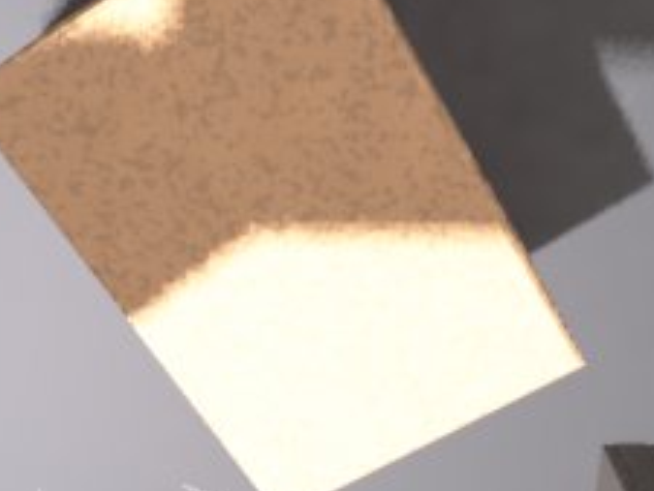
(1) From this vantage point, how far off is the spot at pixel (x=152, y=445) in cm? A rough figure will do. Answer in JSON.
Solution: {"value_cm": 20}
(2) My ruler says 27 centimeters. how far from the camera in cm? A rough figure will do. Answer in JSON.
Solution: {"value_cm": 27}
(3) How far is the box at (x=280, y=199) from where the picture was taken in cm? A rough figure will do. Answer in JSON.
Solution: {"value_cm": 18}
